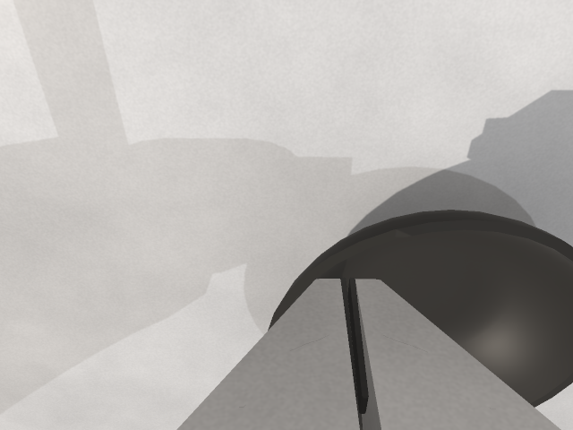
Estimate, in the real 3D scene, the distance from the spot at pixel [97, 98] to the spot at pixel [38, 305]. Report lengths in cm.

About 8.6 cm apart.

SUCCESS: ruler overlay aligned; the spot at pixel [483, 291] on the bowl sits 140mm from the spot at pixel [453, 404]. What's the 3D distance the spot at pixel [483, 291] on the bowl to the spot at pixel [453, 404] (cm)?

Straight line: 14 cm.

